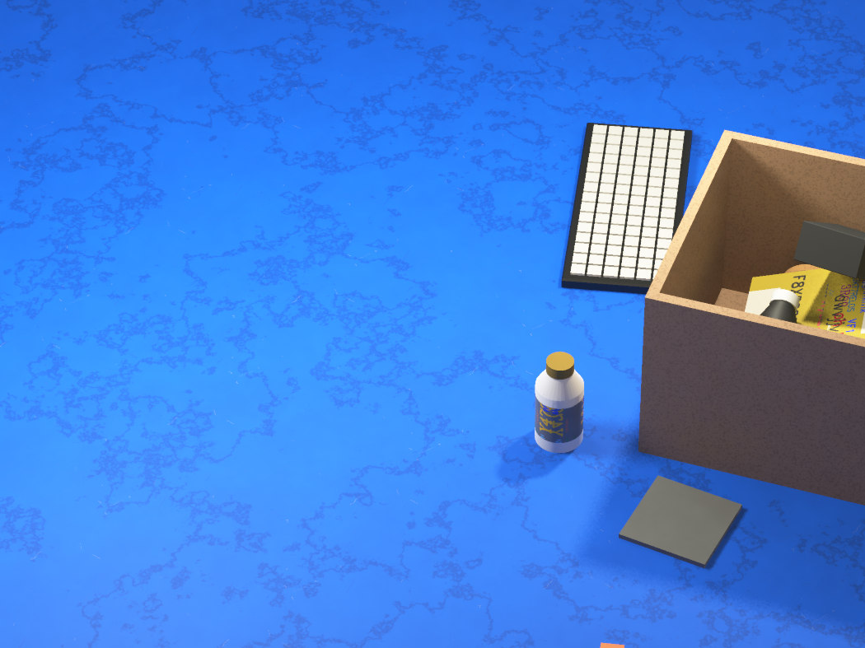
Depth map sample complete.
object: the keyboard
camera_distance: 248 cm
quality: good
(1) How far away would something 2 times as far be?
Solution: 496 cm
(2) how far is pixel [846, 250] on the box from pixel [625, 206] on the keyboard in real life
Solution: About 32 cm
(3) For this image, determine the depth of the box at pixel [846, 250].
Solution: About 221 cm
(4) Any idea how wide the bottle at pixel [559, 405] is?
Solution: About 4 cm
